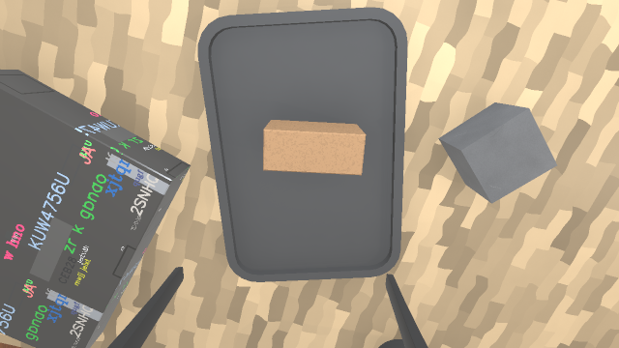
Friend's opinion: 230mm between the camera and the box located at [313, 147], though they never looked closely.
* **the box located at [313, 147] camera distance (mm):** 228
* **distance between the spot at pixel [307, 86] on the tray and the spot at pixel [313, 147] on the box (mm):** 62
